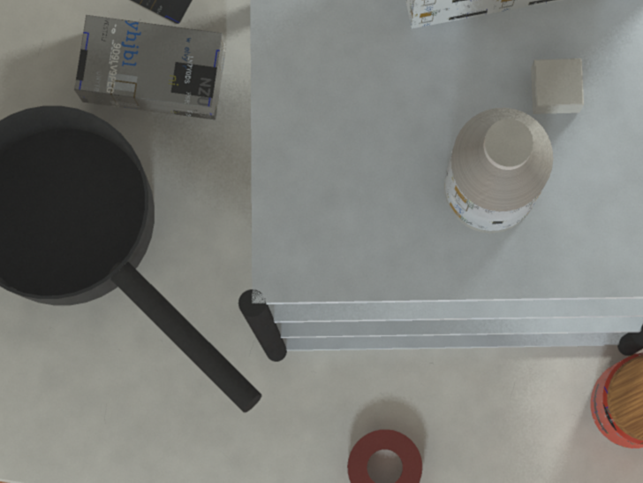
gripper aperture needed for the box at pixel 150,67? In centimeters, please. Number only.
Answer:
8
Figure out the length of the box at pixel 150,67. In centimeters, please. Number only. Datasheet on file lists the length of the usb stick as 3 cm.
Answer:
13
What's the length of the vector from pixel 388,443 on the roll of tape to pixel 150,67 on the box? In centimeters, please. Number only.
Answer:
40
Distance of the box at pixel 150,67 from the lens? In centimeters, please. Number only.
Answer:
209
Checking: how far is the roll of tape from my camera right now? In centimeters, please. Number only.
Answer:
209
